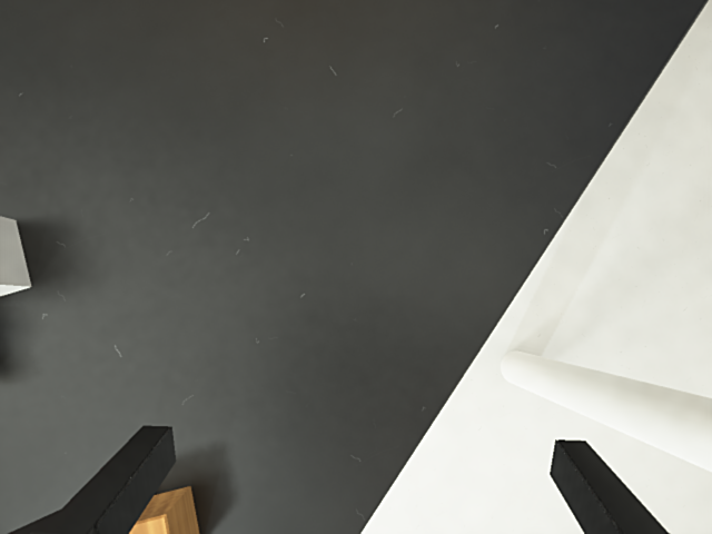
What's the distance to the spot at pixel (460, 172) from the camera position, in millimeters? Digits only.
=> 246
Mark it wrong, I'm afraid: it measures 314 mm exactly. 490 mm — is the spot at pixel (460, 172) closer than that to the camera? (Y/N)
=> Y.
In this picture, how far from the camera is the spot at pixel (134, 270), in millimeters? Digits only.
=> 298
